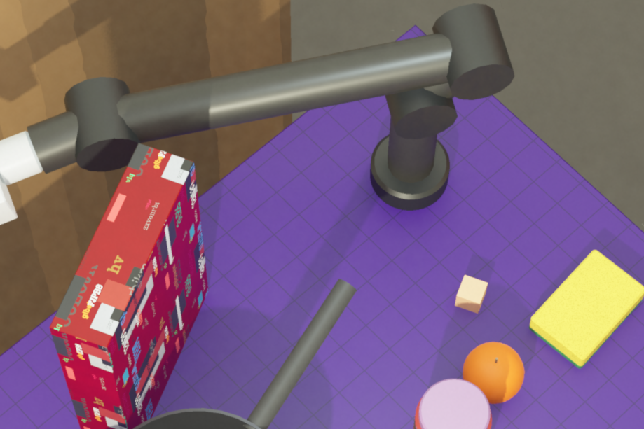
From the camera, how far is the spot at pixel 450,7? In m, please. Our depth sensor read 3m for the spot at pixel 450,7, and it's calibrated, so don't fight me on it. The camera is 3m from the spot at pixel 450,7.
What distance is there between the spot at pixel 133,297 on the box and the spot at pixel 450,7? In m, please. It comes to 1.39m.
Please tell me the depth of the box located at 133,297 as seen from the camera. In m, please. That's 1.72m.
